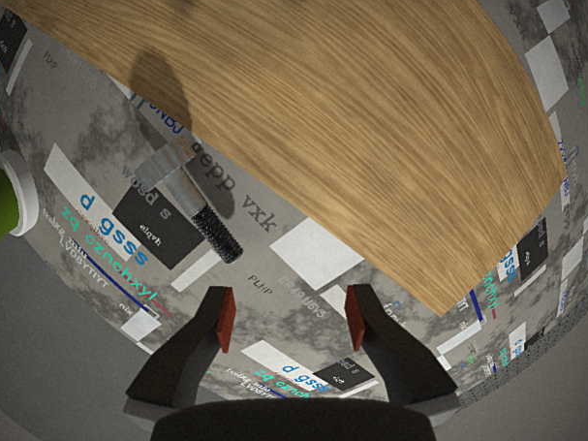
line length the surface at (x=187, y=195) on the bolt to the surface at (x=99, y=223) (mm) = 111
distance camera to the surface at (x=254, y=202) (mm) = 177
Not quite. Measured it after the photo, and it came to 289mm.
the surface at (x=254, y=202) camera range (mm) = 289
